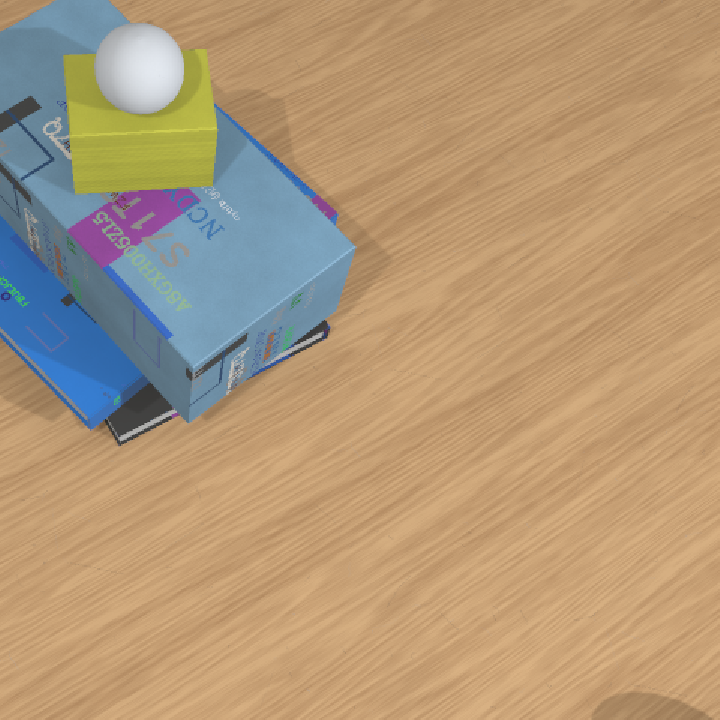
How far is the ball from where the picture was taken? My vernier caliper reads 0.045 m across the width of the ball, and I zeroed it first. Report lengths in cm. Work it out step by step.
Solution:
Real span = 4.5 cm (given)
Edges: (95, 68), (183, 68)
Span in pixels = 183 - 95 = 88 px
Focal length ≈ 1170 px
Distance = focal length · real span / span in pixels = 1170 · 4.5 / 88 = 59.8 cm
